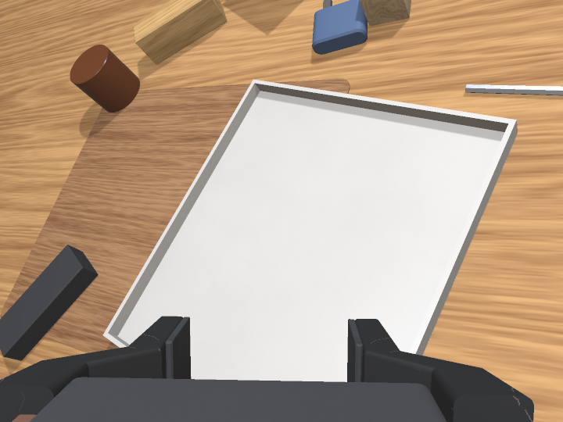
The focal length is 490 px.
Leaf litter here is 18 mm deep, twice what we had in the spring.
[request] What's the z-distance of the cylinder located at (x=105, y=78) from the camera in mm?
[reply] about 430 mm
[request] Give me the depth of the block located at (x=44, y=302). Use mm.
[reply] about 361 mm
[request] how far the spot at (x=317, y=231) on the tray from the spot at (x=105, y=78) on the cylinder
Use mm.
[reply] about 254 mm
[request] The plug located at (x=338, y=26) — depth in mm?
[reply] about 359 mm
